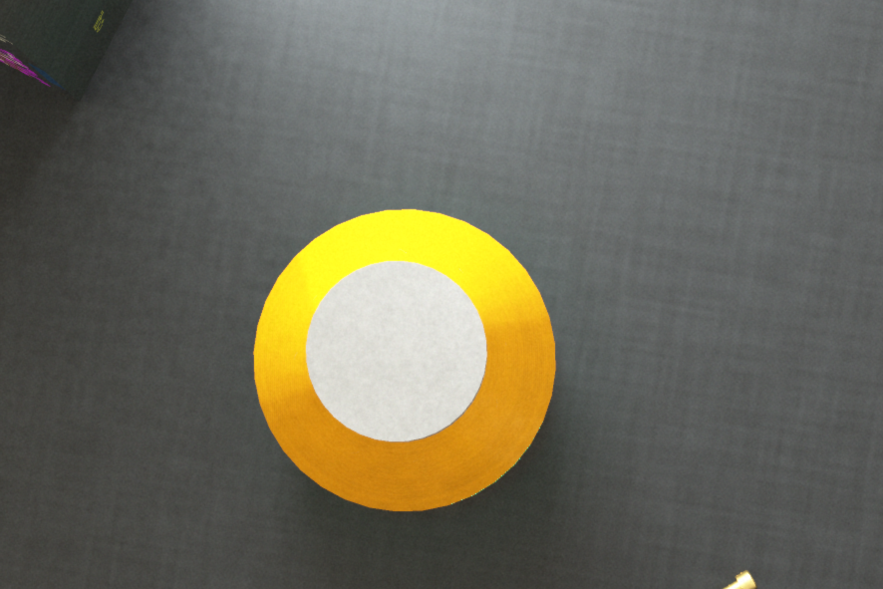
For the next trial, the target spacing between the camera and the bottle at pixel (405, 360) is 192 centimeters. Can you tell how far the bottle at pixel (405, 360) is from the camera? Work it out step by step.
True size ≈ 5.4 cm
Endpoints: (263, 313), (546, 407)
Apparent size = sqrt((546 - 263)^2 + (407 - 313)^2) = 298 px
Focal length ≈ 3170 px
Depth = focal length * true size / apparent size = 3170 * 5.4 / 298 = 57.4 cm
